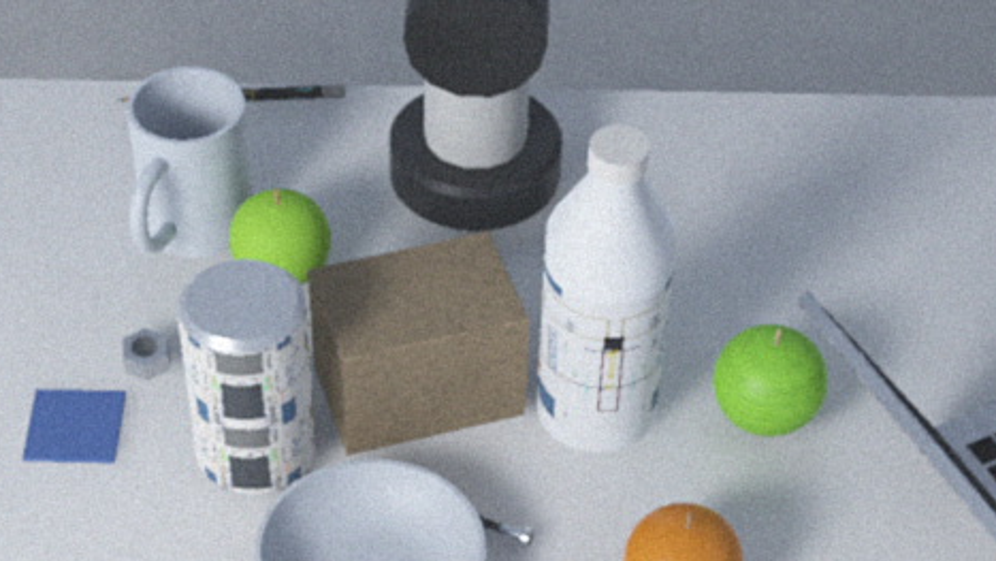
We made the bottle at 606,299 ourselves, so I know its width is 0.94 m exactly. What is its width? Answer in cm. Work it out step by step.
0.94 m can't be right, so I'll go by the picture.
Distance ≈ 112.5 cm
Endpoints: (545, 284), (668, 293)
Size in pixels = sqrt((668 - 545)^2 + (293 - 284)^2) = 123 px
Focal length ≈ 2150 px
Physical size = distance * size in pixels / focal length = 112.5 * 123 / 2150 = 6.4 cm
